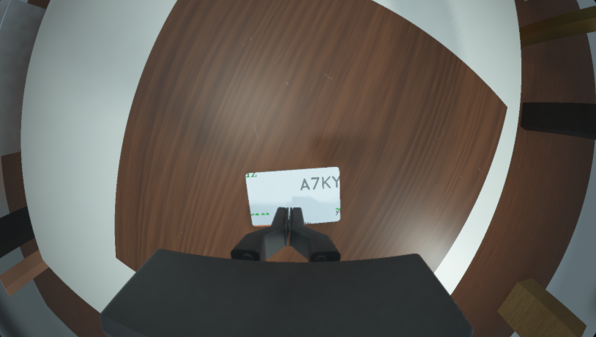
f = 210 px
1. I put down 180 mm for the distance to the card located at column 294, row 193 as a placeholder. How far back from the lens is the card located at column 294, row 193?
195 mm
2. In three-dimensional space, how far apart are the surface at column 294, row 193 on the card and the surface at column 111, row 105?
241 mm
